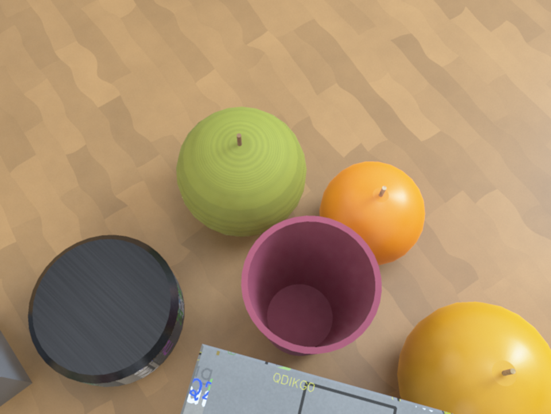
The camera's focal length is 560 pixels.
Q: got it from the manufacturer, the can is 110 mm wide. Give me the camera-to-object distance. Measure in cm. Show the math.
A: Real size ≈ 11.0 cm (as stated)
Edge pixels: (37, 351), (173, 273)
Size in the image = √((173 − 37)² + (351 − 273)²) = 157 px
Depth = focal length × real size / size in the image = 560 × 11.0 / 157 = 39.2 cm
